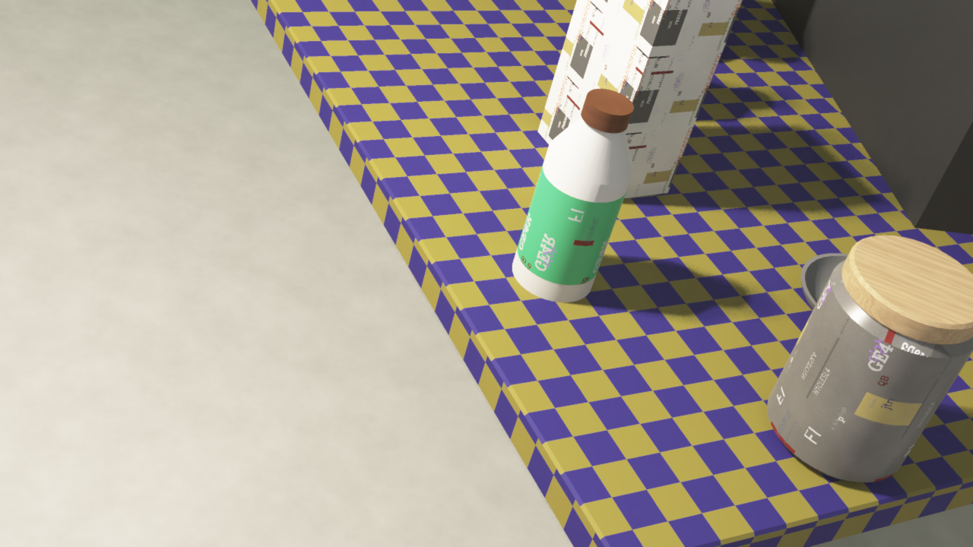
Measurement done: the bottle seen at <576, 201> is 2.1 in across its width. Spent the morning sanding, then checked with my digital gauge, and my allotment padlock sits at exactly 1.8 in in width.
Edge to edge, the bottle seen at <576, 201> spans 2.1 in.
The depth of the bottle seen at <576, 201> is 30.4 in.
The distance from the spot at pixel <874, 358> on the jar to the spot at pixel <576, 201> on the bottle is 7.8 in.
